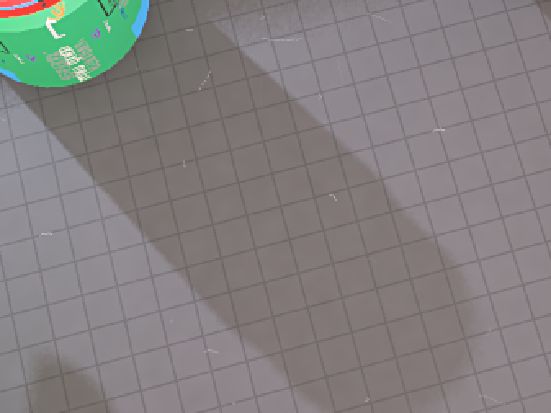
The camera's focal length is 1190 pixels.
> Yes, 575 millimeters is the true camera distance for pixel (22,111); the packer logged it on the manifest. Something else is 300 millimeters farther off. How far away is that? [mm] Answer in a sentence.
That would be 875 millimeters.
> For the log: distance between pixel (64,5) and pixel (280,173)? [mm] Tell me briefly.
Straight line: 129 millimeters.
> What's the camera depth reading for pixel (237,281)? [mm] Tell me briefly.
550 millimeters.
